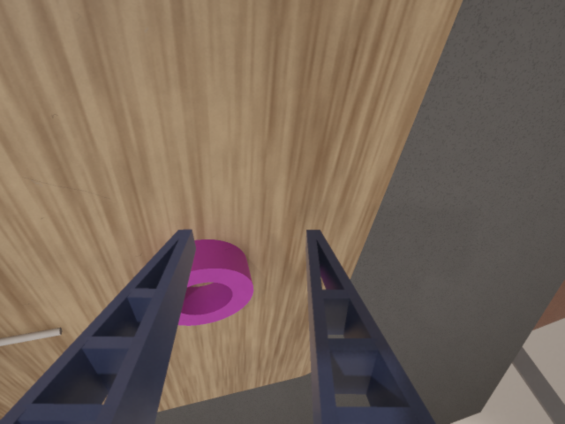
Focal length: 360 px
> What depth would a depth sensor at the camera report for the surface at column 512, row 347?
Its depth is about 55.2 cm.
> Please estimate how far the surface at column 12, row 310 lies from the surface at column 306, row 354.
24.3 cm
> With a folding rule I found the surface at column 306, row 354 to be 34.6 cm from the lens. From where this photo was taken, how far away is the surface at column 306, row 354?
You said it's 34.6 cm.
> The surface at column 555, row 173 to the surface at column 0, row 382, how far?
Straight line: 38.9 cm.
